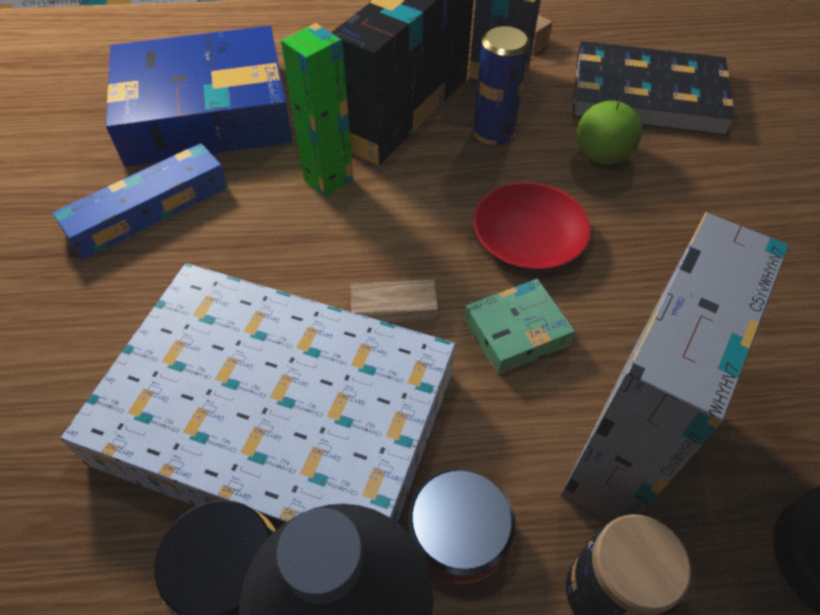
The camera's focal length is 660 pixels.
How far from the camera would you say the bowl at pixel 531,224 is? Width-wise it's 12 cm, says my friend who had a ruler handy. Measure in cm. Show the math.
Physical size: about 12.0 cm (given)
Edge pixels: (474, 225), (589, 225)
Size in pixels = 589 - 474 = 115 px
Distance = focal length * physical size / size in pixels = 660 * 12.0 / 115 = 68.9 cm
